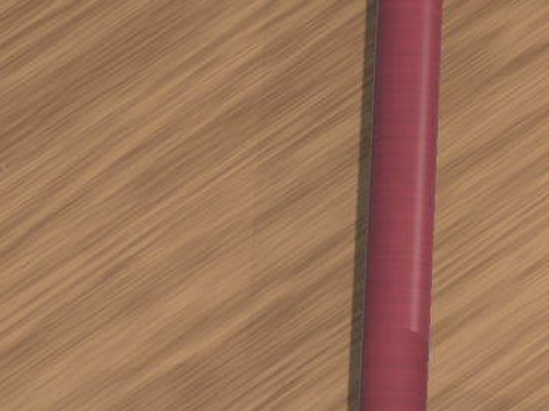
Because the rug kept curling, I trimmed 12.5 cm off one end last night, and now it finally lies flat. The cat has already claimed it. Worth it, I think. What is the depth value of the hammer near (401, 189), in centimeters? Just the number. 73.5
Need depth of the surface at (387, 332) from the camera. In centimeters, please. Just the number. 72.5
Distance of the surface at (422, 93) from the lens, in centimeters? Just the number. 74.4
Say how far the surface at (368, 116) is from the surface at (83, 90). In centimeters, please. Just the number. 10.9
